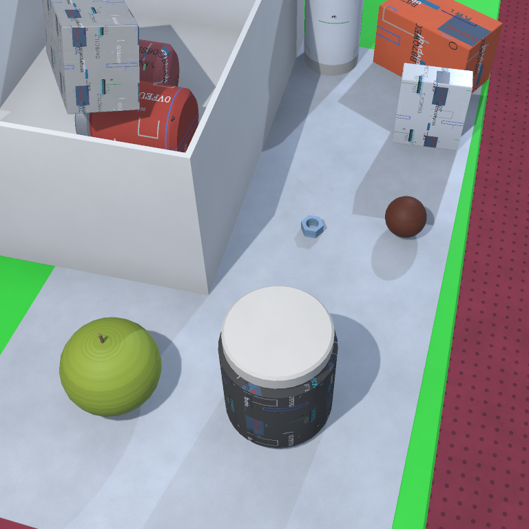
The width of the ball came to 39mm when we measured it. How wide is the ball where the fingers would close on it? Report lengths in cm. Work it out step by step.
Real size = 3.9 cm (from the question)
No estimate is needed, so the answer is 3.9 cm.
